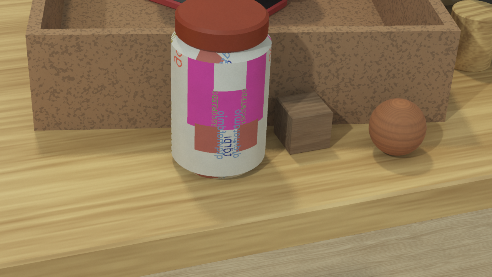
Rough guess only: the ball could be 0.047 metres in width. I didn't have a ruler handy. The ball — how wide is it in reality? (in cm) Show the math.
Distance from the camera ~ 64.9 cm
Edge pixels: (368, 126), (426, 126)
Size in pixels = 426 - 368 = 58 px
Focal length ~ 950 px
Physical size = distance from the camera * size in pixels / focal length = 64.9 * 58 / 950 = 4.0 cm
